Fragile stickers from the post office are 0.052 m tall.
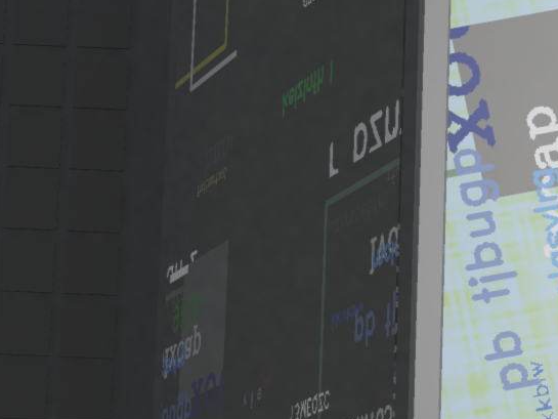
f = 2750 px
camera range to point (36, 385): 0.8 m
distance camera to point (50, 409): 0.8 m
